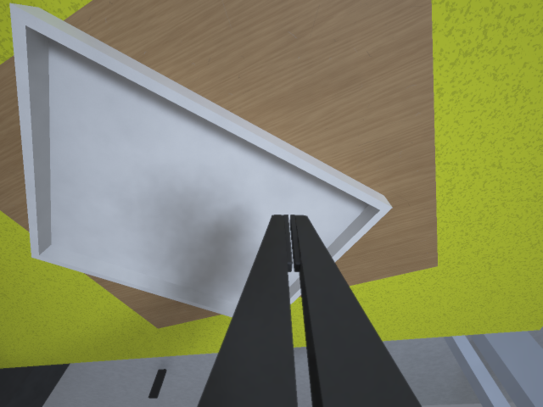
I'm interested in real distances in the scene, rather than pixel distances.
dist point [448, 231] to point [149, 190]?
Approx. 32.1 cm.
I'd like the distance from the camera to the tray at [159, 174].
Approx. 21.9 cm.
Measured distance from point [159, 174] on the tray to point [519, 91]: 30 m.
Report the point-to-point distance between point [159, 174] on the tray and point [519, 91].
About 30.4 cm, going by the photo. Is 30 m a typo?
